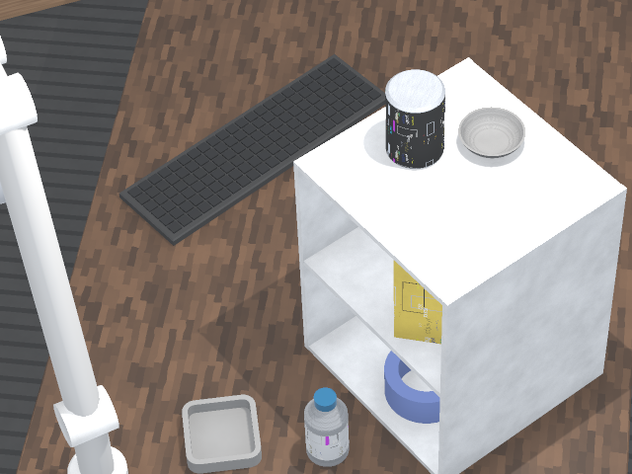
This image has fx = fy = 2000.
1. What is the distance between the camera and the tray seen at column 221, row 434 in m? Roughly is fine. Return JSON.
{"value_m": 2.7}
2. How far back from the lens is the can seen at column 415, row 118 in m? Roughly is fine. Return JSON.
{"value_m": 2.4}
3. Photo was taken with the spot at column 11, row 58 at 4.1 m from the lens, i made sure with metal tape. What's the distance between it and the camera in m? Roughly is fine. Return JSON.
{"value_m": 4.1}
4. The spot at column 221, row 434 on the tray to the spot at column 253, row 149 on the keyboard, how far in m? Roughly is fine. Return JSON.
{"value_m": 0.5}
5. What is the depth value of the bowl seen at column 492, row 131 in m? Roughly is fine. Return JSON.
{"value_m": 2.5}
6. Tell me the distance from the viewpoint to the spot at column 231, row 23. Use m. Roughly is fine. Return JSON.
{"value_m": 3.3}
